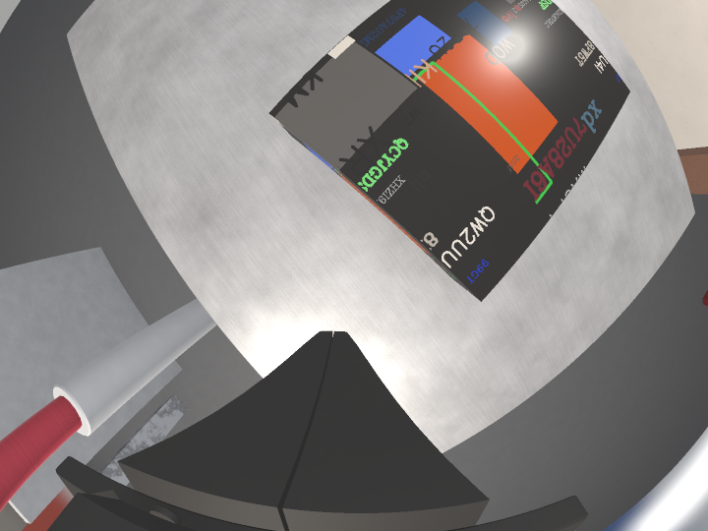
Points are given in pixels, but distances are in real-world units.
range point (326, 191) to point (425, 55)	11.4 cm
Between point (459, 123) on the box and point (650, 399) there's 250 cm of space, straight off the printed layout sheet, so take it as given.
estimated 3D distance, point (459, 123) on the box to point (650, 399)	250 cm
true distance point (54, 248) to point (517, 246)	208.1 cm
